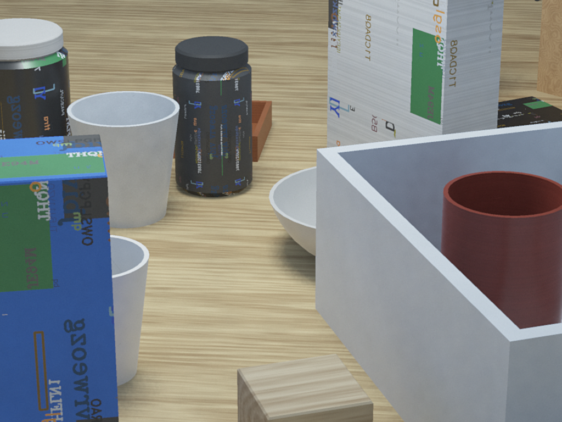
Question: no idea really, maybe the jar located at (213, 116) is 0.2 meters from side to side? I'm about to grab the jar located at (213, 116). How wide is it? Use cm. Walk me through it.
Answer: Distance from the camera: about 127.8 cm
Edge pixels: (178, 116), (251, 116)
Span in pixels = 251 - 178 = 73 px
Focal length: about 1550 px
Actual span = distance from the camera * span in pixels / focal length = 127.8 * 73 / 1550 = 6.0 cm
